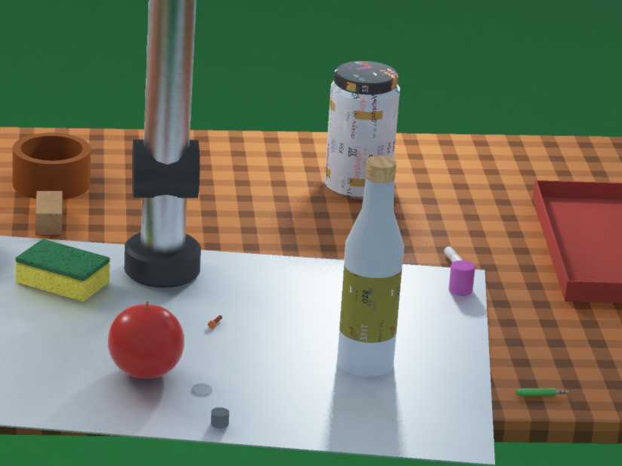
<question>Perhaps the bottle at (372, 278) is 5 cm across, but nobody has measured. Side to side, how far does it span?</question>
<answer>around 6 cm</answer>
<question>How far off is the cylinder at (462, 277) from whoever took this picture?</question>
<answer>around 252 cm</answer>
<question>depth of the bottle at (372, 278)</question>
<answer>around 231 cm</answer>
